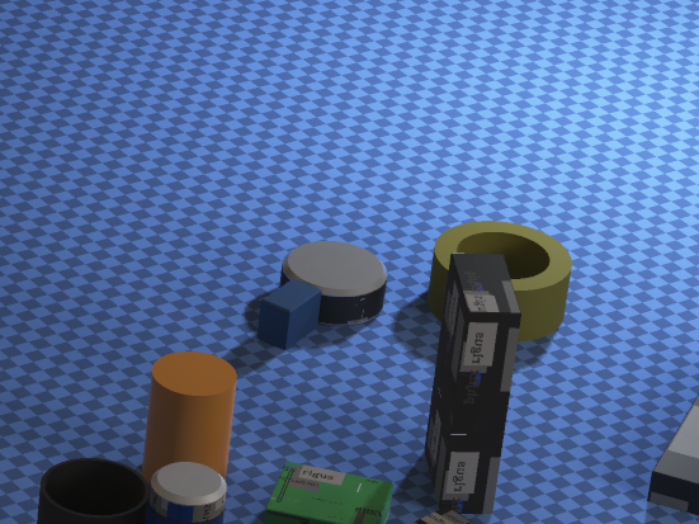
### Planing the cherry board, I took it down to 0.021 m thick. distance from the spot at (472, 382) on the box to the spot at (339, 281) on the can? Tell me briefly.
Close to 0.3 m.

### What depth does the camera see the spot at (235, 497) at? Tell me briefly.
Around 3.38 m.

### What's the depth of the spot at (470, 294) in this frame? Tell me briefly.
Estimated at 3.33 m.

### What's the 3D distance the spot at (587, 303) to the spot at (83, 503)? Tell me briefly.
~0.62 m

